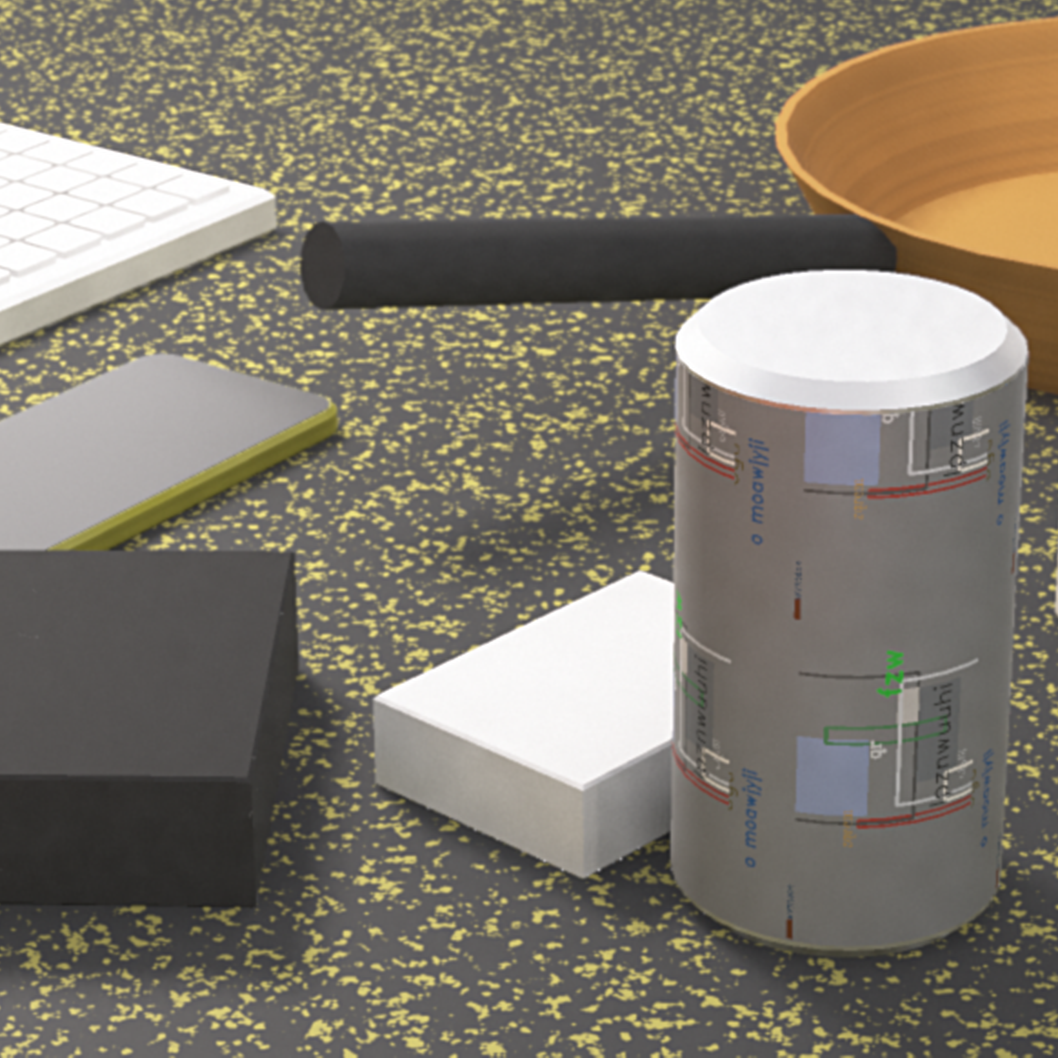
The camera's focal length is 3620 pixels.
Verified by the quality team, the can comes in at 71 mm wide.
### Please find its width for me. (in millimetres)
71 mm

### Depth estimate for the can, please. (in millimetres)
743 mm

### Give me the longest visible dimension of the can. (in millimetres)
147 mm

